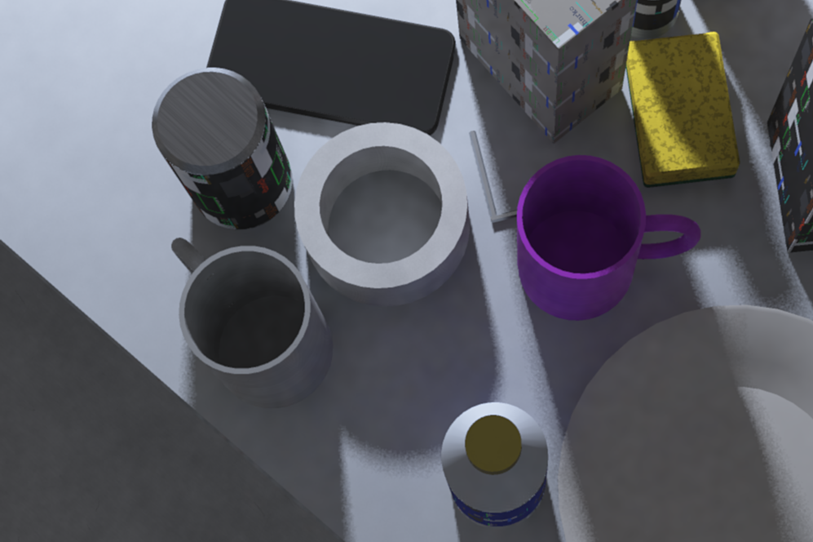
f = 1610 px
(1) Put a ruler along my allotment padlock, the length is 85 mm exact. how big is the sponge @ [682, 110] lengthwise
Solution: 97 mm
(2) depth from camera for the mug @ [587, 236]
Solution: 1030 mm
